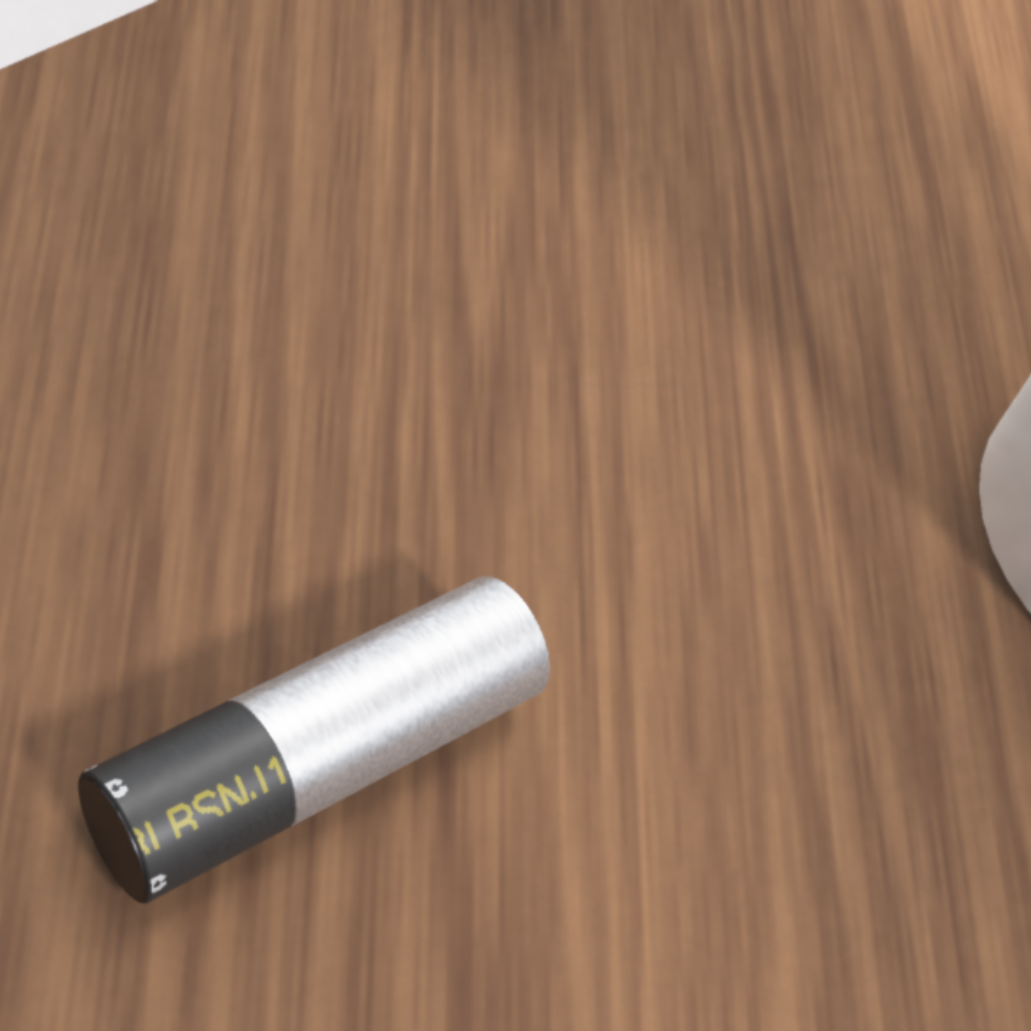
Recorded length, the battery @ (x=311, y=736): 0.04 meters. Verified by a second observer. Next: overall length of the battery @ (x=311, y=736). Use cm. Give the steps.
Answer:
True span ~ 4.0 cm, as given
Answer: 4.0 cm
